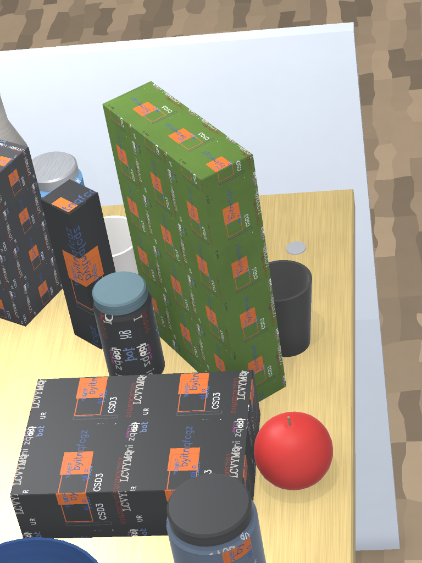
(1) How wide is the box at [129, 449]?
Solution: 0.22 metres
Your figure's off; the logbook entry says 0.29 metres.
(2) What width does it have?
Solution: 0.29 metres
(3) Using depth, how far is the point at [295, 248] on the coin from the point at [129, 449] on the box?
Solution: 0.52 metres
